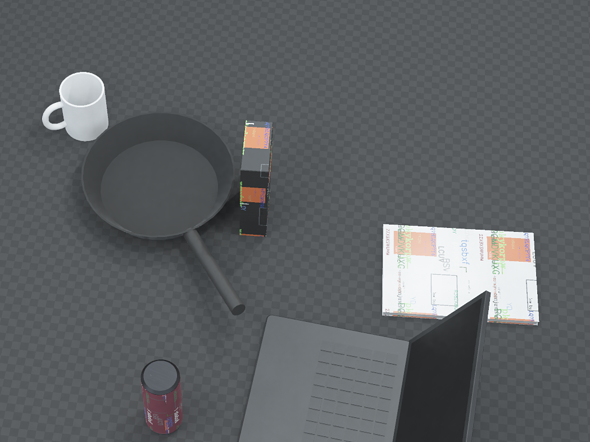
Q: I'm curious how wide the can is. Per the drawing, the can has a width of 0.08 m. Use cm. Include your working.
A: Physical size ≈ 8.0 cm (from the question)
So the width is 8.0 cm.
